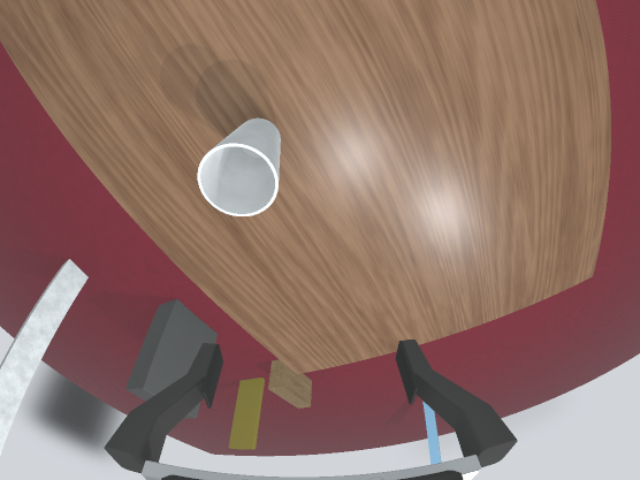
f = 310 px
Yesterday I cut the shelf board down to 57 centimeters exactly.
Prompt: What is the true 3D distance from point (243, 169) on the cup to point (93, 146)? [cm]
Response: 24.3 centimeters

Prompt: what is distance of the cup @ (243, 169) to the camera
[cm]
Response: 34.5 centimeters

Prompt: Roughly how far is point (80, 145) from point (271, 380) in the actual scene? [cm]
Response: 190 centimeters

